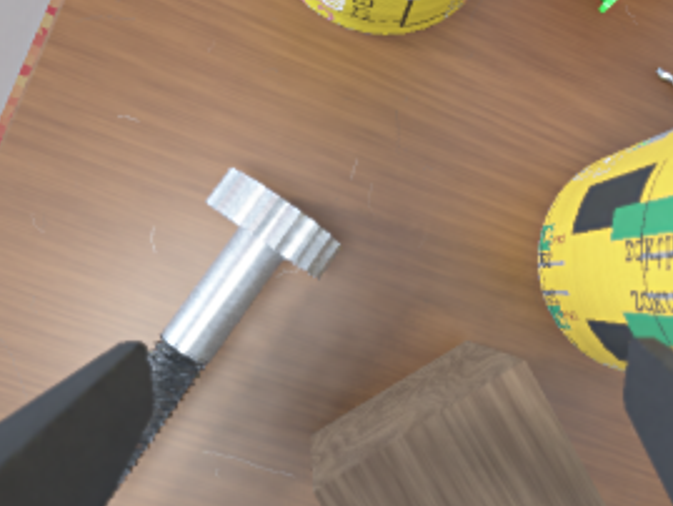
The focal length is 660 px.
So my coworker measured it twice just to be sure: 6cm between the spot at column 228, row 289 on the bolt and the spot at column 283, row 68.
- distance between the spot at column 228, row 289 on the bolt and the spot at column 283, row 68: 6cm
